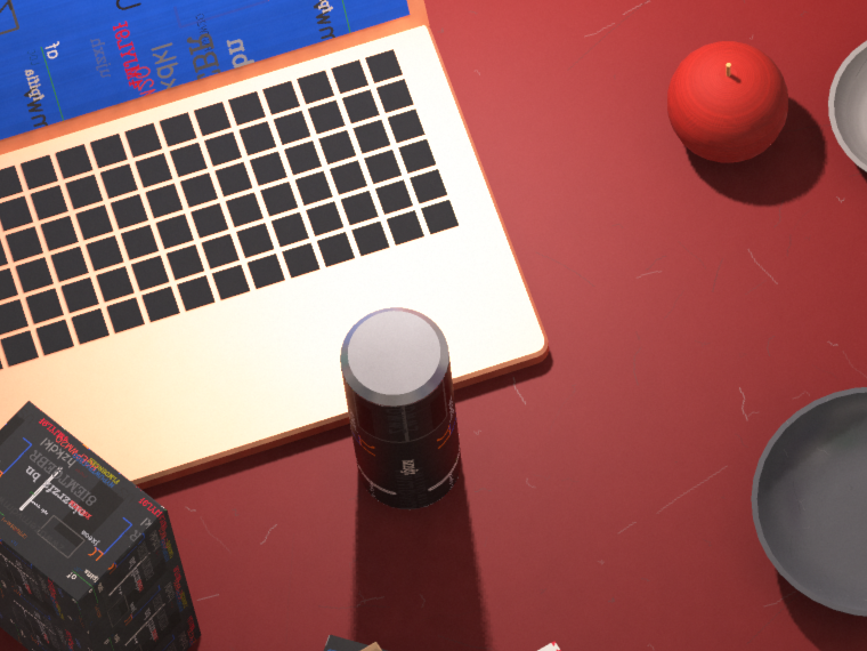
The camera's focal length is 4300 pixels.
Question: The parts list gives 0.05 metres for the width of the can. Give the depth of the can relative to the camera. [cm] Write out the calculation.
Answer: True size ≈ 5.0 cm (as stated)
Edge pixels: (350, 414), (454, 401)
Size in pixels = √((454 - 350)² + (414 - 401)²) = 105 px
Distance from the camera = focal length · true size / size in pixels = 4300 · 5.0 / 105 = 204.8 cm
